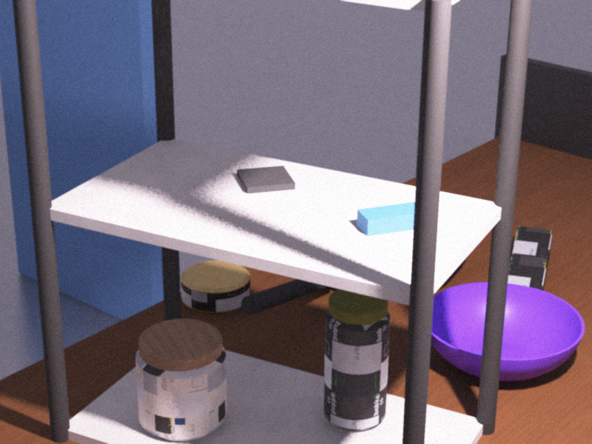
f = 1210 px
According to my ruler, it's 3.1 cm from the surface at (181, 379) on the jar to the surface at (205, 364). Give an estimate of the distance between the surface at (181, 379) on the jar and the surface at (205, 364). 3.1 cm
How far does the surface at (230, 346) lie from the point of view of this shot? about 160.5 cm
